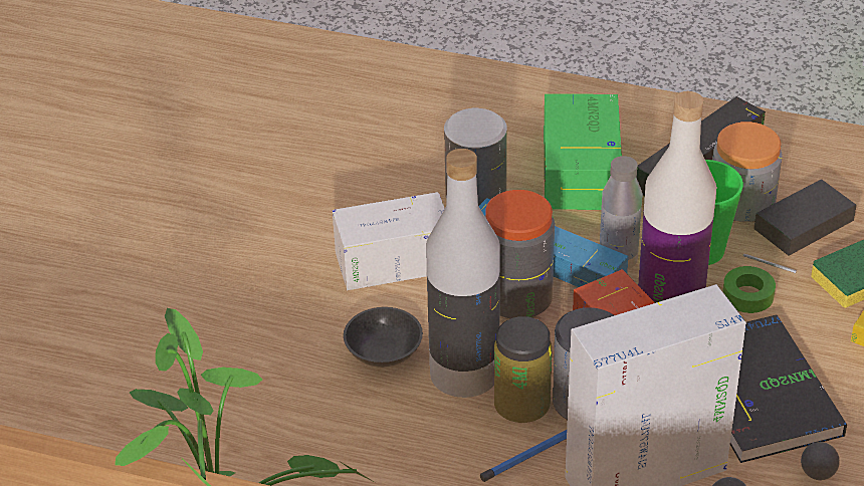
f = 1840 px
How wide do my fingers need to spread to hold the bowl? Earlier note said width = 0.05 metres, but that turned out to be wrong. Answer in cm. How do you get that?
Distance ≈ 203.1 cm
Edges: (344, 337), (421, 337)
Span in pixels = 421 - 344 = 77 px
Real span = distance × span in pixels / focal length = 203.1 × 77 / 1840 = 8.5 cm
